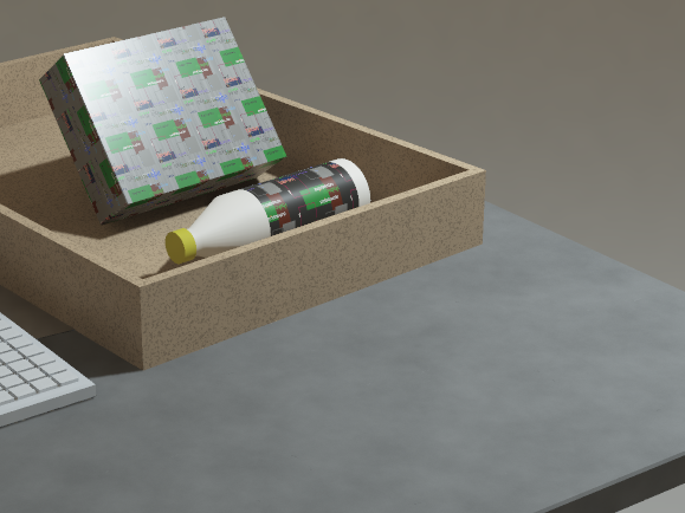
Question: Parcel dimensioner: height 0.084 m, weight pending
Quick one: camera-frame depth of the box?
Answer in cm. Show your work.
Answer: True span ≈ 20.8 cm
Edges: (66, 144), (254, 87)
Apparent span = √((254 - 66)² + (144 - 87)²) = 196 px
Focal length ≈ 1670 px
Distance from the camera = focal length × true span / apparent span = 1670 × 20.8 / 196 = 177.2 cm
